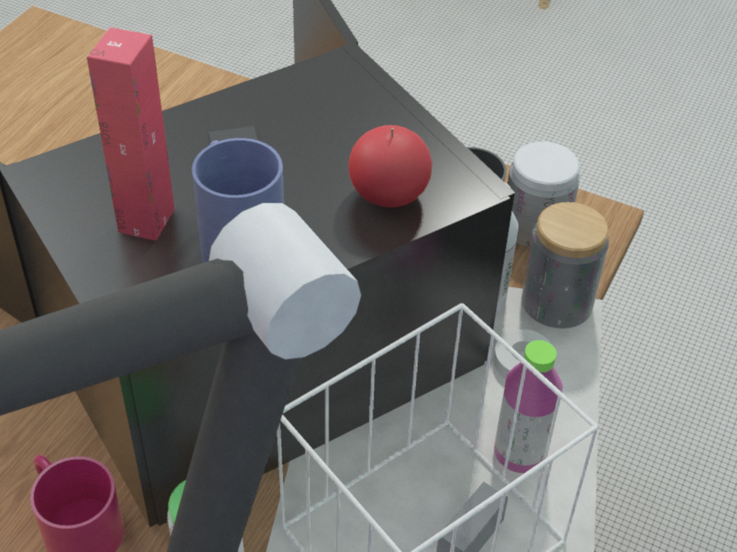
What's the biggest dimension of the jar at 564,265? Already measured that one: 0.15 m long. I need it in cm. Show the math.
Physical size ≈ 15.0 cm (your figure)
Answer: 15.0 cm
